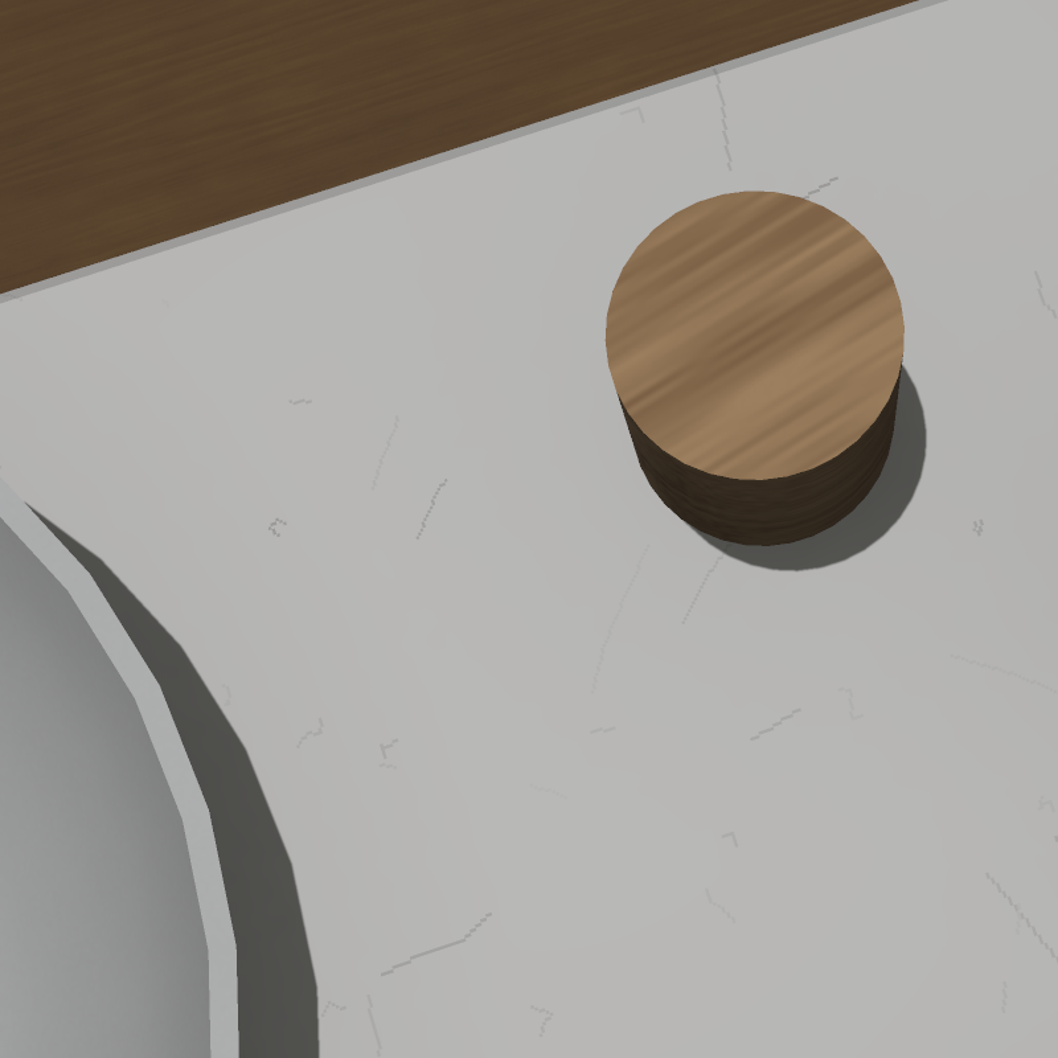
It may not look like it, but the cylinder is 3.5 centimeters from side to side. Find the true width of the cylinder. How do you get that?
Real span = 3.5 cm (as stated)
There's nothing to calculate: the width is 3.5 cm.
